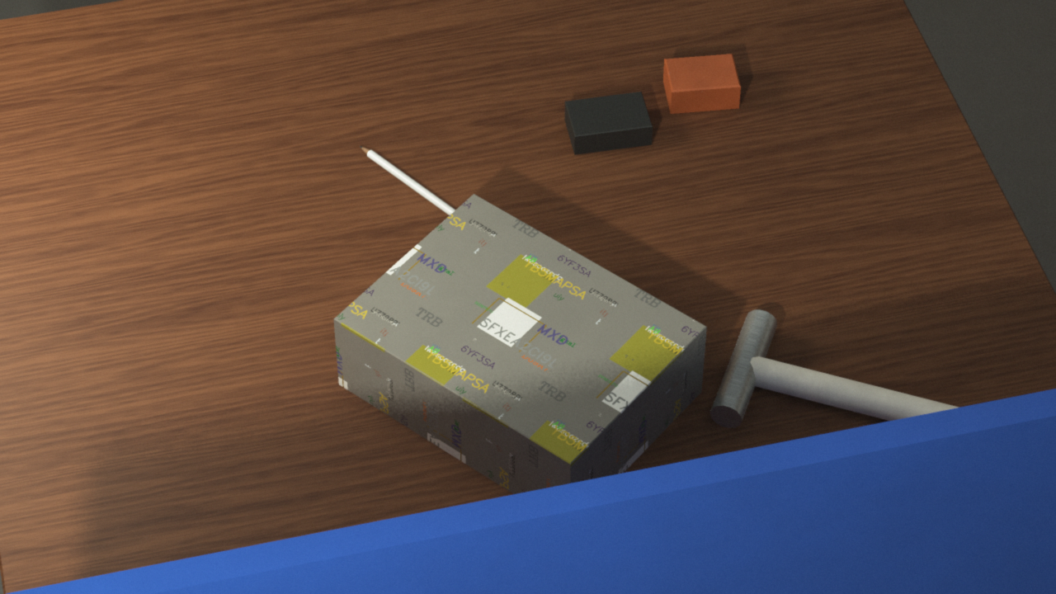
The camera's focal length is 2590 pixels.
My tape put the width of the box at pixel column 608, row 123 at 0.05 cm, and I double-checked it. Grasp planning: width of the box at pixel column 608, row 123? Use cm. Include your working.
0.05 cm can't be right, so I'll go by the picture.
Distance ≈ 232.8 cm
Edges: (605, 96), (612, 150)
Span in pixels = sqrt((612 - 605)^2 + (150 - 96)^2) = 54 px
Actual span = distance * span in pixels / focal length = 232.8 * 54 / 2590 = 4.9 cm
